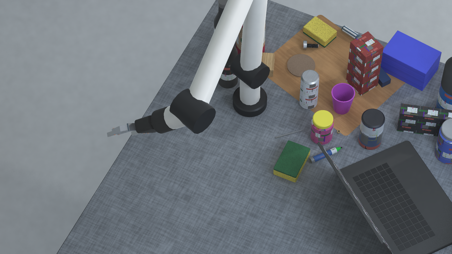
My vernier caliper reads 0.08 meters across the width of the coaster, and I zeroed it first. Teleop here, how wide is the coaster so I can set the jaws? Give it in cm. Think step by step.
True size ≈ 8.0 cm (your figure)
There's nothing to calculate: the width is 8.0 cm.
